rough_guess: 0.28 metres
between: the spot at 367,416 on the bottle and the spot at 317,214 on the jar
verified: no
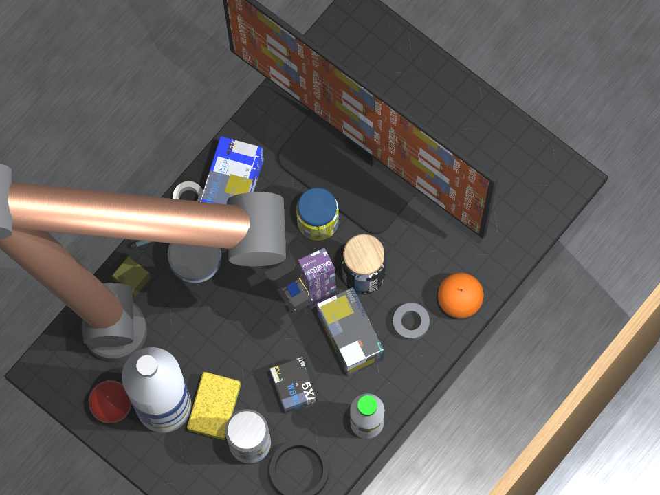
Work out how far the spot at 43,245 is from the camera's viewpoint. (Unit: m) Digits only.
3.15
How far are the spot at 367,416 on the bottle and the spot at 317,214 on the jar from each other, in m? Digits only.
0.34
